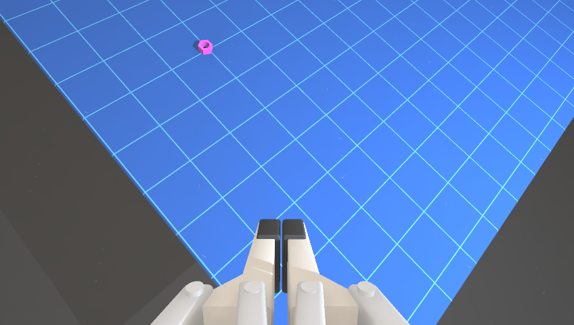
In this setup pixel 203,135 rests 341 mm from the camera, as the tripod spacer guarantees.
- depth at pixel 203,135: 341 mm
